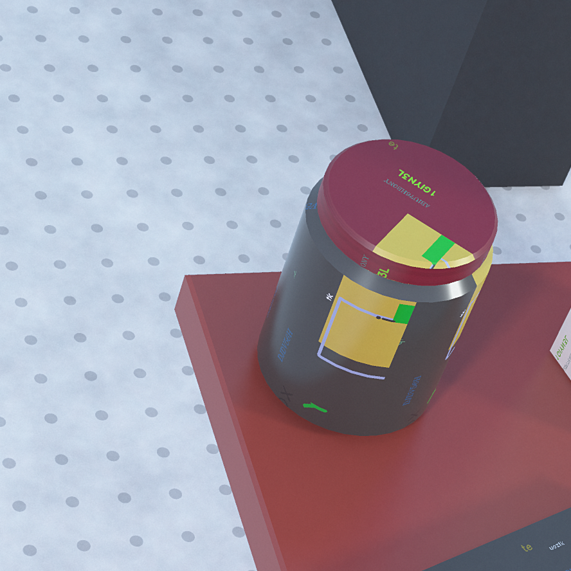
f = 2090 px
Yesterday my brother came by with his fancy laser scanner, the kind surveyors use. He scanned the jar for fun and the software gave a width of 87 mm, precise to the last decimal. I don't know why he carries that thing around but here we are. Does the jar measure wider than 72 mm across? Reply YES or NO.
YES.
